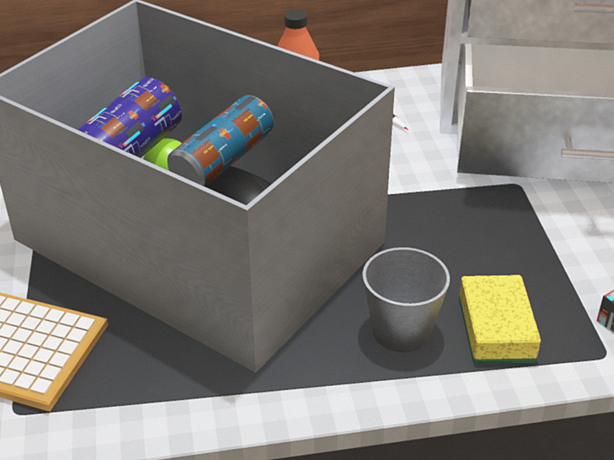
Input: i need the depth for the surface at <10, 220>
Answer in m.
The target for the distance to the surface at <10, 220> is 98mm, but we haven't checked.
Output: around 1.158 m
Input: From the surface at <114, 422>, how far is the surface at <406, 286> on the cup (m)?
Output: around 0.347 m
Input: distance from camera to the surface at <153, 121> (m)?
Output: around 1.116 m
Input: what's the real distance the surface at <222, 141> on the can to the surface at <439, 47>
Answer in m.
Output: around 0.738 m
